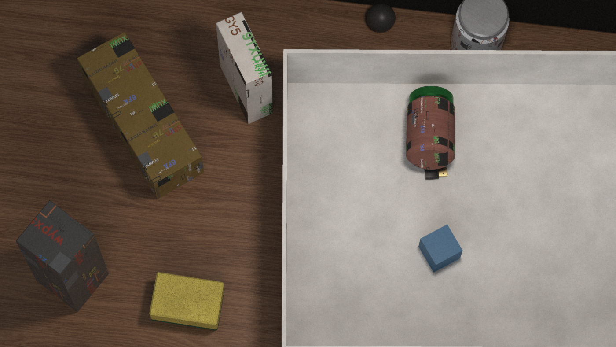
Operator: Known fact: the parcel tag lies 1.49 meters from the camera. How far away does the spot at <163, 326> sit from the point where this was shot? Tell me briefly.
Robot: 2.55 meters.
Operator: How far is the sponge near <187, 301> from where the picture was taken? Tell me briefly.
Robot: Close to 2.52 meters.
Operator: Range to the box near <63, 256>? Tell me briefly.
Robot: About 2.36 meters from the camera.
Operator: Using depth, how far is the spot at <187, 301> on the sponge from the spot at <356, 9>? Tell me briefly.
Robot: It comes to 0.48 meters.
